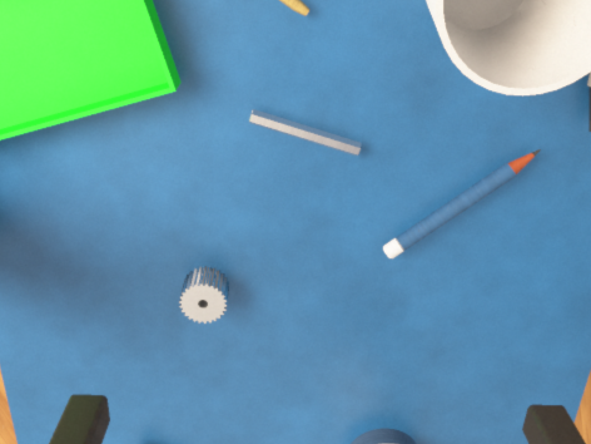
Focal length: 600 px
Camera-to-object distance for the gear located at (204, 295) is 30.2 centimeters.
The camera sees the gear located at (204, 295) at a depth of 30.2 centimeters.
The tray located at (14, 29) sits 25.5 centimeters from the camera.
